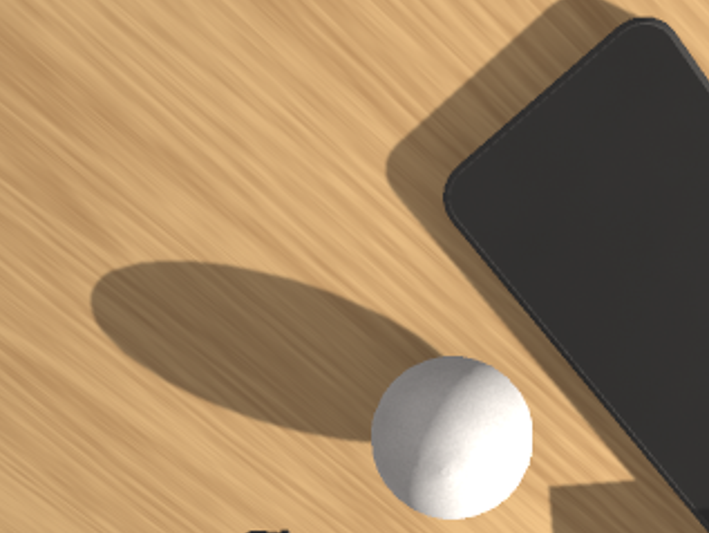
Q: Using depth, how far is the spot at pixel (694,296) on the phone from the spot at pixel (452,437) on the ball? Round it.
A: ~8 cm
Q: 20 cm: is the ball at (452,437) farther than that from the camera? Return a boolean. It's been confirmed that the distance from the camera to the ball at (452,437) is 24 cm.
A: true
